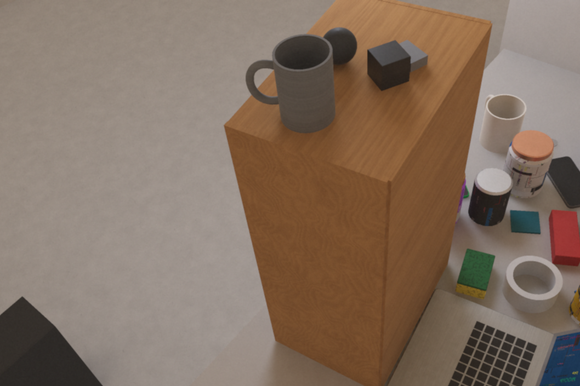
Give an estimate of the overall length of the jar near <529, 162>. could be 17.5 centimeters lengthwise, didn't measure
14.6 centimeters
